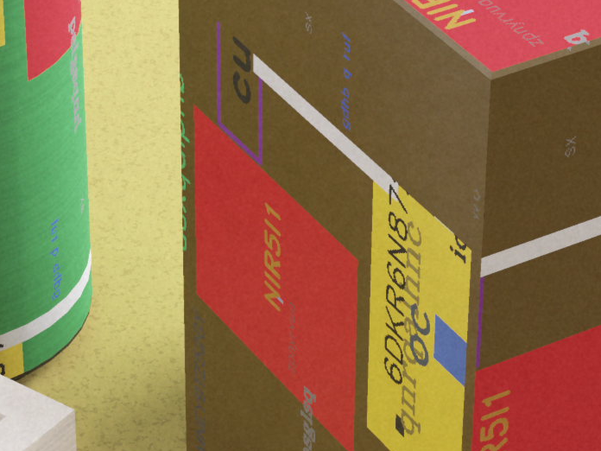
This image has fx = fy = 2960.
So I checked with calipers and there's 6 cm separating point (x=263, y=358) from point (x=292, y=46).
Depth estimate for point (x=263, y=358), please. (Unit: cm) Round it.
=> 45 cm.
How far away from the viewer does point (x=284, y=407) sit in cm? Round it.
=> 45 cm.
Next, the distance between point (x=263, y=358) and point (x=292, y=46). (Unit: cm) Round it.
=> 6 cm.
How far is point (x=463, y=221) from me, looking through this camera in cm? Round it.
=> 38 cm.
